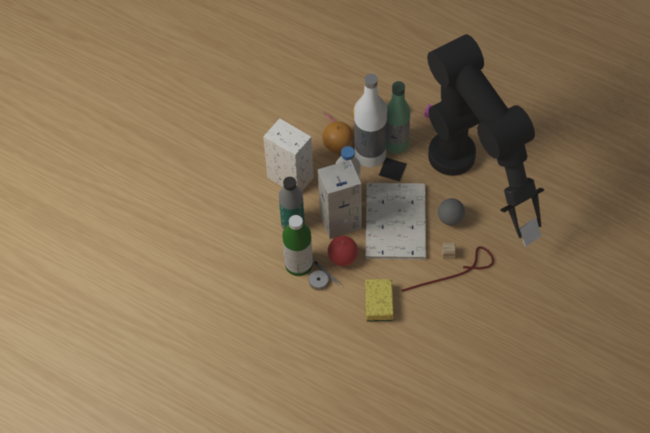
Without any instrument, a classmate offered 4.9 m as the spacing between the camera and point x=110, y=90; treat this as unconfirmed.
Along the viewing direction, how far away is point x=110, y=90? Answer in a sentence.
Relative to the camera, point x=110, y=90 sits at a depth of 3.68 m.
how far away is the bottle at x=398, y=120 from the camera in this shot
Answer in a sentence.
The range from the camera to the bottle at x=398, y=120 is 3.44 m.
